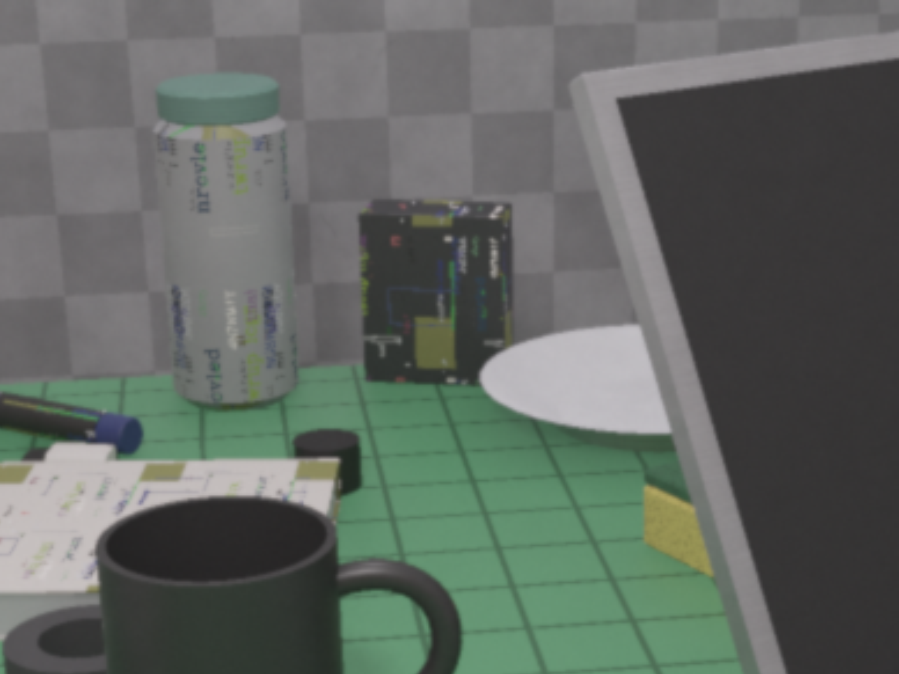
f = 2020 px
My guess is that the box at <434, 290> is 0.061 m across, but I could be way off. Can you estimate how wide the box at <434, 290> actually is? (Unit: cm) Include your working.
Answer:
Distance from the camera ≈ 96.8 cm
Endpoints: (362, 292), (510, 292)
Span in pixels = 510 − 362 = 148 px
Actual span = distance from the camera × span in pixels ÷ focal length = 96.8 × 148 ÷ 2020 = 7.1 cm
